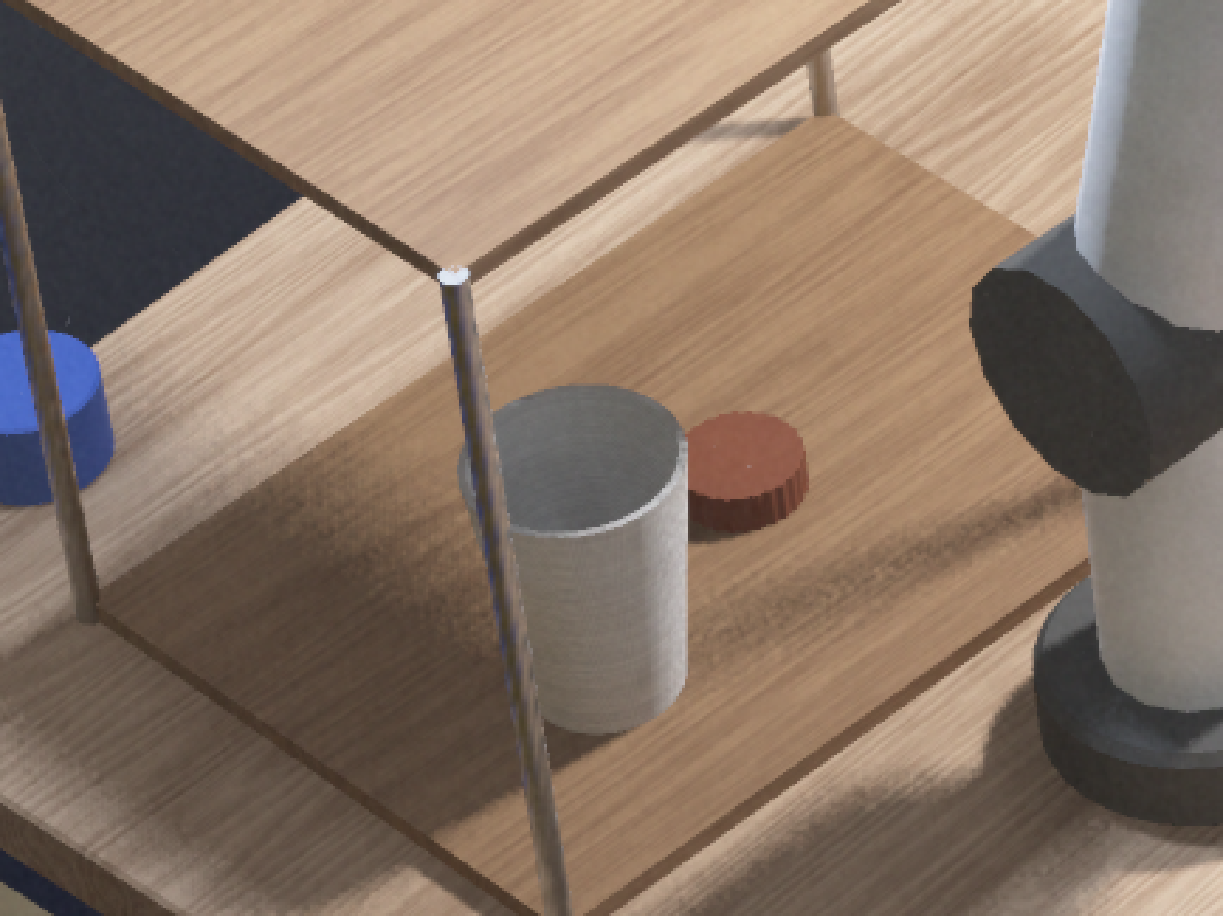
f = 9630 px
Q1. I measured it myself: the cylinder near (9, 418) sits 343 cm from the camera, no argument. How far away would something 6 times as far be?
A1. That would be 2058 cm.

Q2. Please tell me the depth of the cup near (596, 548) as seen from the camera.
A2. The camera depth at the cup near (596, 548) is 325 cm.

